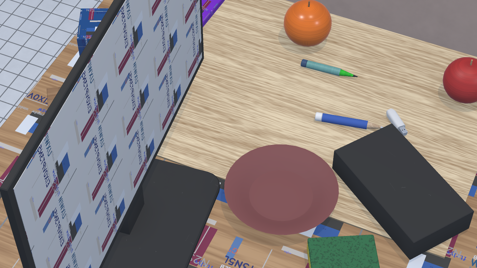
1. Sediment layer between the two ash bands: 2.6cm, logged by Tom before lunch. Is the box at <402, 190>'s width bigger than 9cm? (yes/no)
yes
